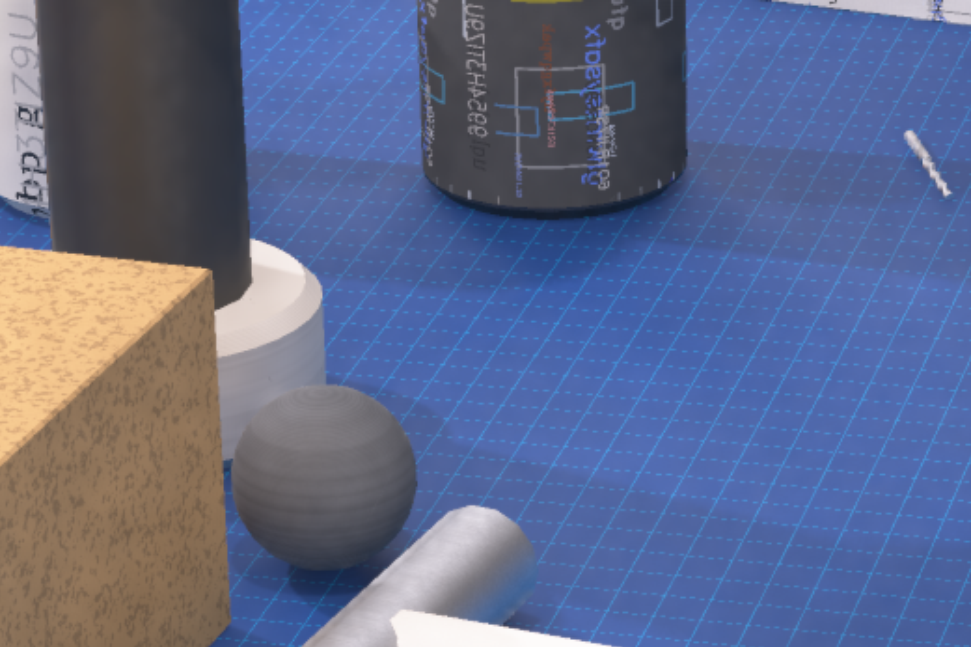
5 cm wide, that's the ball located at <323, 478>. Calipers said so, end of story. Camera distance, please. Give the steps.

True span = 5.0 cm (from the question)
Edges: (232, 477), (416, 477)
Span in pixels = 416 - 232 = 184 px
Focal length ≈ 4640 px
Depth = focal length × true span / span in pixels = 4640 × 5.0 / 184 = 126.1 cm
